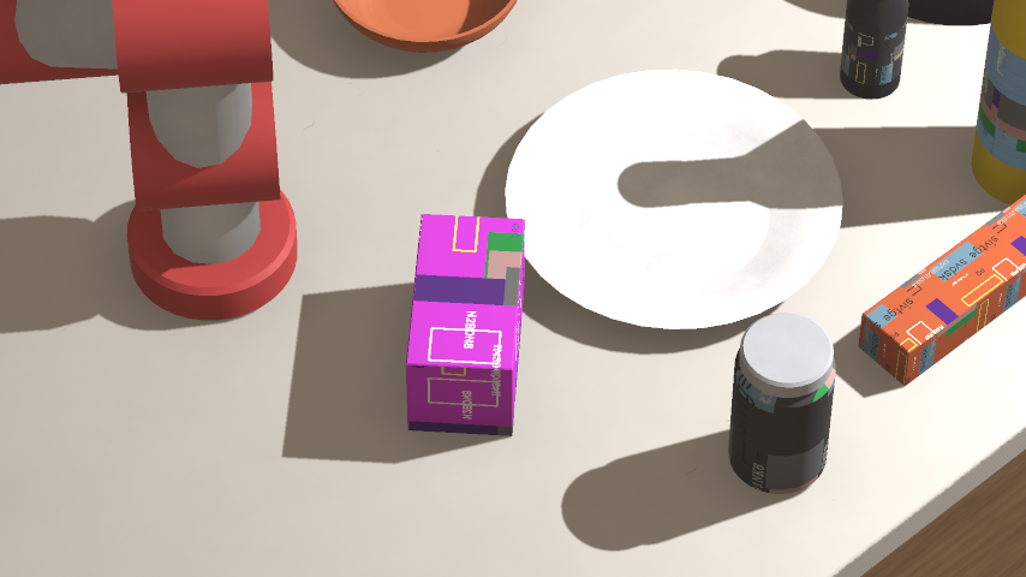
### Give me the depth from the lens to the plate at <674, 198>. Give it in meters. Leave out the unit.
2.69

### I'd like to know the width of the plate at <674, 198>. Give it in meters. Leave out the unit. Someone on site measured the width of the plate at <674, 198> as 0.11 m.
0.11

